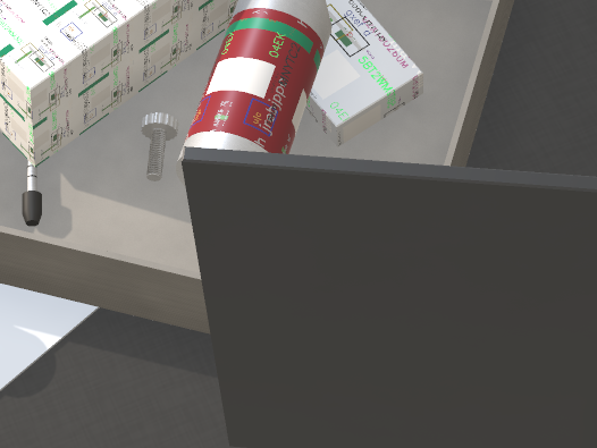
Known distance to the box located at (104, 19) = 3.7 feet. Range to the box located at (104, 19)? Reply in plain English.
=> The camera is 3.7 feet from the box located at (104, 19).
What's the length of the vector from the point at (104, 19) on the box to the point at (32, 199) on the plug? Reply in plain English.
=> It comes to 0.3 feet.
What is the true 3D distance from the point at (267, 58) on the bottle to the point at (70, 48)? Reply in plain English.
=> Straight line: 0.3 feet.
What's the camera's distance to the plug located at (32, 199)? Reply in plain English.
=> 3.8 feet from the camera.
